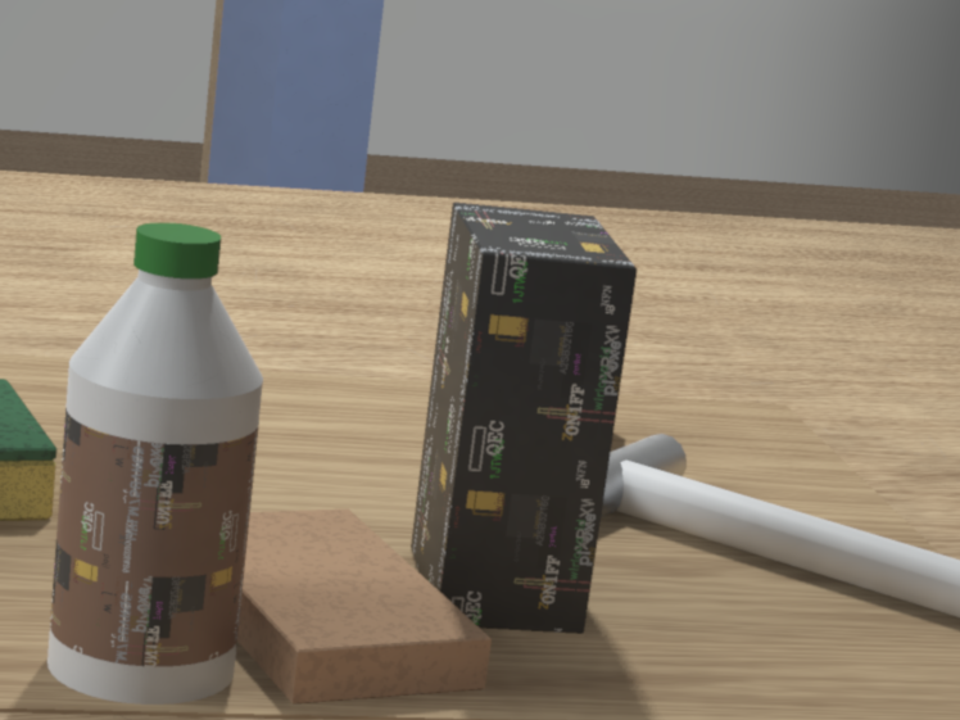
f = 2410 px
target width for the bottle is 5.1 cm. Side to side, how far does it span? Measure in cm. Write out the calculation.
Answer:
Distance from the camera ≈ 86.9 cm
Endpoints: (63, 454), (253, 472)
Apparent span = √((253 - 63)² + (472 - 454)²) = 191 px
True span = distance from the camera × apparent span / focal length = 86.9 × 191 / 2410 = 6.9 cm
